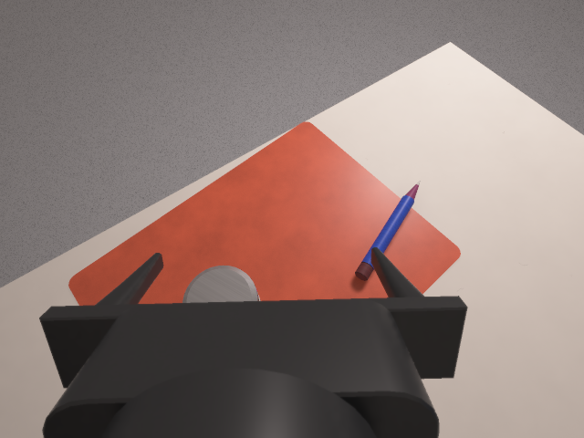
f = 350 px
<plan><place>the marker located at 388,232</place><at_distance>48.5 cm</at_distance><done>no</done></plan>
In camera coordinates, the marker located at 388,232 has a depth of 39.7 cm.
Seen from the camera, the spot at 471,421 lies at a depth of 32.4 cm.
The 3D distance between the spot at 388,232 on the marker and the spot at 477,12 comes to 233.3 cm.
